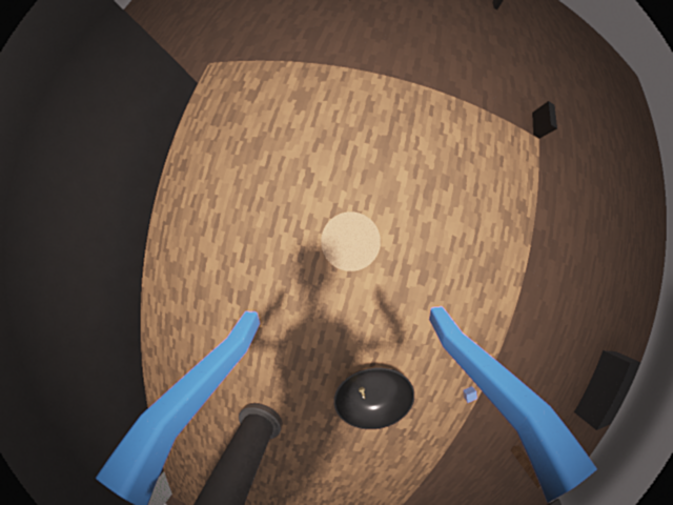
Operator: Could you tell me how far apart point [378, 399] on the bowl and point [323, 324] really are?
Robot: I get 6.9 inches.
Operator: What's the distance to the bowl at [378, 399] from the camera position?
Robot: Roughly 14.9 inches from the viewpoint.
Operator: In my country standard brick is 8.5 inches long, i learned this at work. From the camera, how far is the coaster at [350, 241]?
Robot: 14.6 inches from the camera.
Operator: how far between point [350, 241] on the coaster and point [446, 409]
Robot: About 15 inches, straight-line.
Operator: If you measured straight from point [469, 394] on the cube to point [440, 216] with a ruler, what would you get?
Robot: That's roughly 13.1 inches.
